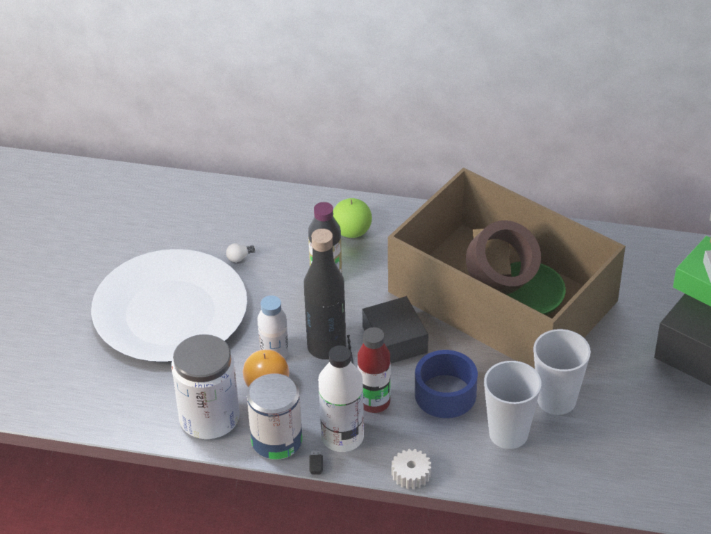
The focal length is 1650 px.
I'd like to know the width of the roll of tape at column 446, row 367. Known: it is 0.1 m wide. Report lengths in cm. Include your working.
Actual size = 10.0 cm (as stated)
No estimate is needed, so the answer is 10.0 cm.
